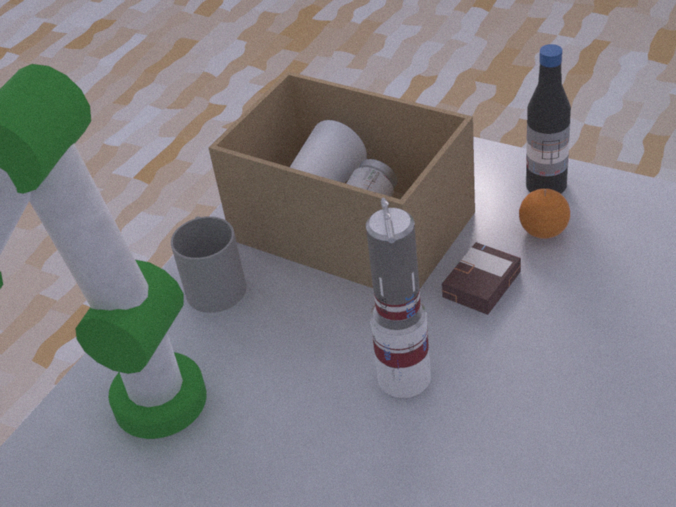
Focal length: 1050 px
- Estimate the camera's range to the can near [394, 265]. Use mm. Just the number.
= 1153
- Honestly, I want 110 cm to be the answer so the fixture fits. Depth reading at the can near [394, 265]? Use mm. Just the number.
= 1153
